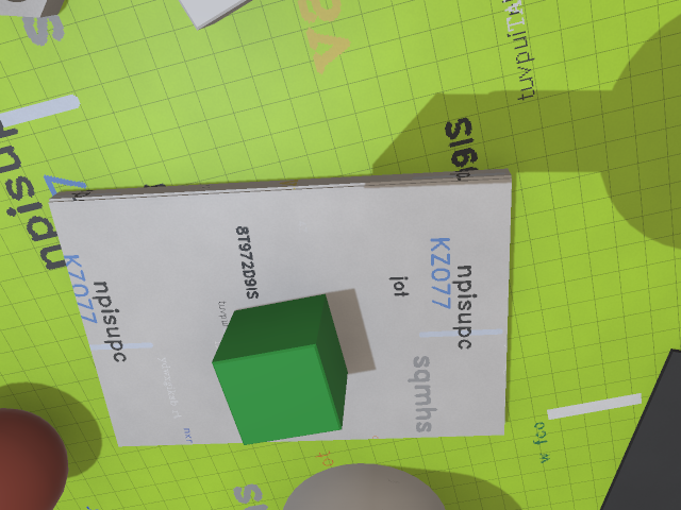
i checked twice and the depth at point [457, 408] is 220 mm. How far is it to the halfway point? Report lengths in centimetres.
Going by the figure you gave, it's 11 centimetres.
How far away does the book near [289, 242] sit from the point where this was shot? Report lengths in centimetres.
It's 19.8 centimetres away.
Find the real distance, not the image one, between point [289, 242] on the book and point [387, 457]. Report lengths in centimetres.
Straight line: 9.5 centimetres.
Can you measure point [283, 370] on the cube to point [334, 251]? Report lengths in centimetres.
It comes to 4 centimetres.
